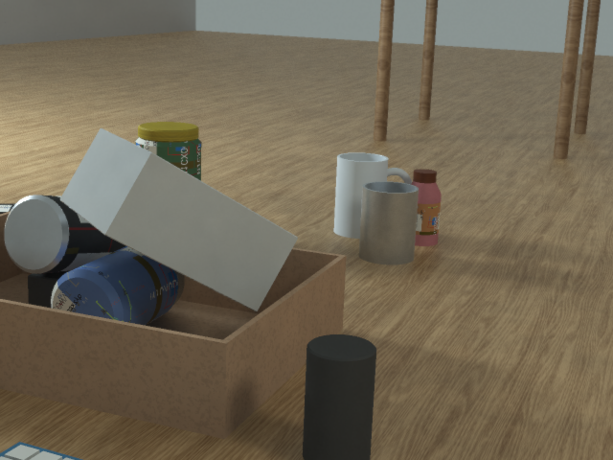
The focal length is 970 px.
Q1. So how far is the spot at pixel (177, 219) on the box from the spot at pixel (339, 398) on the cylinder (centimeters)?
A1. ~21.6 centimetres

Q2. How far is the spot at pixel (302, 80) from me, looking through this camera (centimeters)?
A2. ~326.1 centimetres

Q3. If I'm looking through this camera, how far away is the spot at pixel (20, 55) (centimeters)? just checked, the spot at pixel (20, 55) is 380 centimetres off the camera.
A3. 380 centimetres

